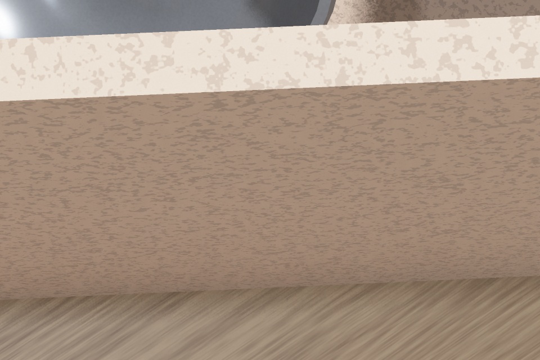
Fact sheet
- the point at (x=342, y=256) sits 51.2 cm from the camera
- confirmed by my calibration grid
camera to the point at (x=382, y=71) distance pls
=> 28.9 cm
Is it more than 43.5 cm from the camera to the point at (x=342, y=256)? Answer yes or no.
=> yes
